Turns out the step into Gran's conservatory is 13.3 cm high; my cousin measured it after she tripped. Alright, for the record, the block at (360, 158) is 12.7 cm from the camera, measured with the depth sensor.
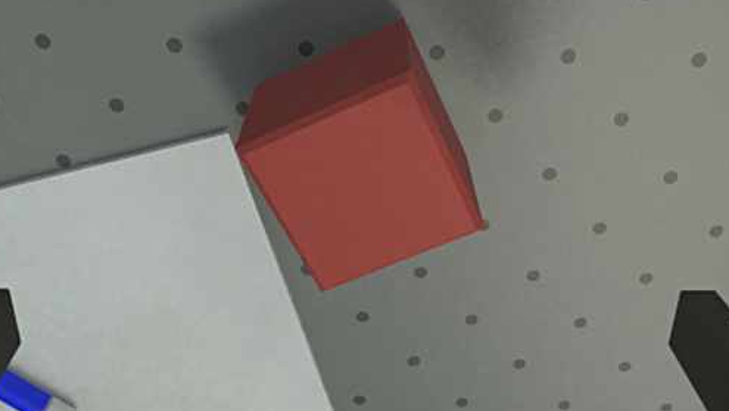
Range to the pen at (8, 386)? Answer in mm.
179 millimetres

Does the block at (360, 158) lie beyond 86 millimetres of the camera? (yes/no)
yes

